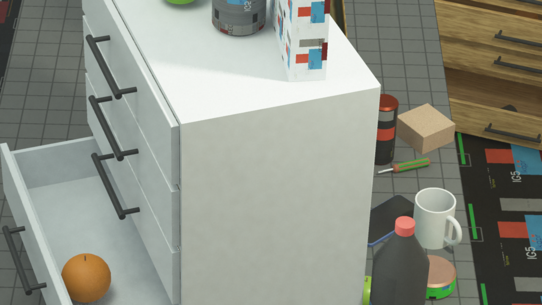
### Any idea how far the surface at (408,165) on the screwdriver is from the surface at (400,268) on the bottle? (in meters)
roughly 0.62 m

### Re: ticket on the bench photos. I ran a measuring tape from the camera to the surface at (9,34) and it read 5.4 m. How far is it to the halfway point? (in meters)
That would be 2.7 m.

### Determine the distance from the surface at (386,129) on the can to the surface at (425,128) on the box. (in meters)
It comes to 0.12 m.

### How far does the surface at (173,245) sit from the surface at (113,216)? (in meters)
Straight line: 0.45 m.

